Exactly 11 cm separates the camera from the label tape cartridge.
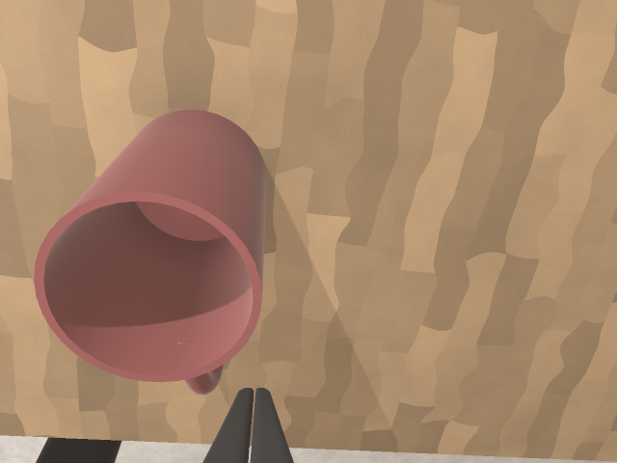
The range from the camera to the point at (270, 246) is 27.6 cm.
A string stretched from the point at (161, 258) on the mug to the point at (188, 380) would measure 7 cm.
